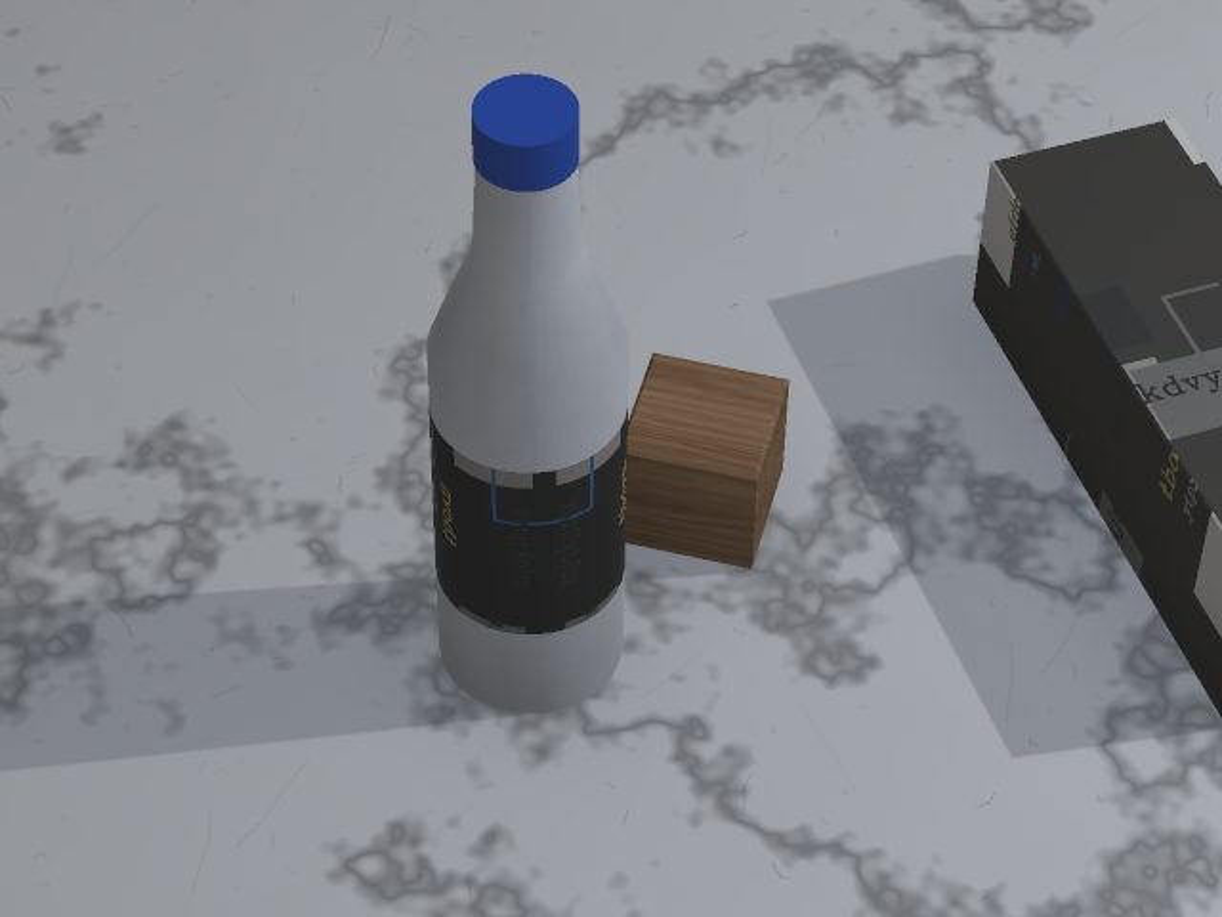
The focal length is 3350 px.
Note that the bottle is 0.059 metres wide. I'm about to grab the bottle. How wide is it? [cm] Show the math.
Actual span = 5.9 cm (your figure)
Answer: 5.9 cm
